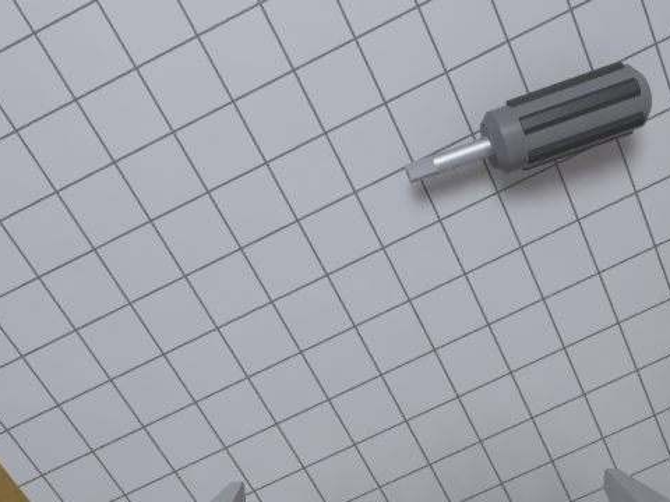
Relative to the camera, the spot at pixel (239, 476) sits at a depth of 25.1 centimetres.
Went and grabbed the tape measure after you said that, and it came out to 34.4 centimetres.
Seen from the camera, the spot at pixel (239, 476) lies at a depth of 34.4 centimetres.
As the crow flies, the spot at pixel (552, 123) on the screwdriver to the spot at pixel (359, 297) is 13.4 centimetres.
